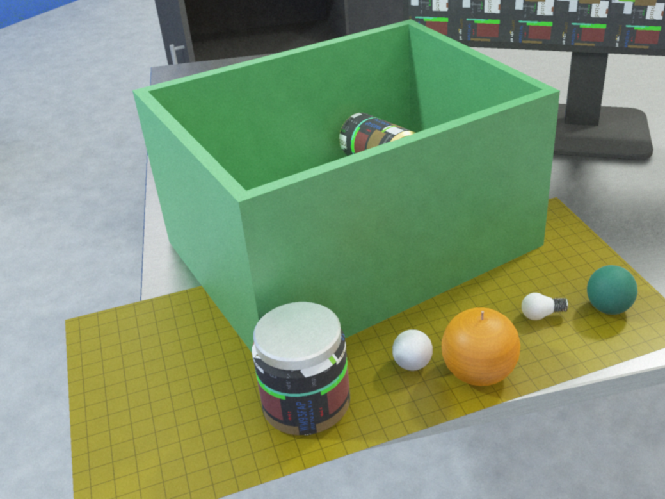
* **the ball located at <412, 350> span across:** 4.2 centimeters
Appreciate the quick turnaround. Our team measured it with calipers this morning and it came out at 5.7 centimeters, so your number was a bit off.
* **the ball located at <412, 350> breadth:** 5.7 centimeters
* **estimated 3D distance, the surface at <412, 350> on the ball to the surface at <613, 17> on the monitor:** 87.8 centimeters
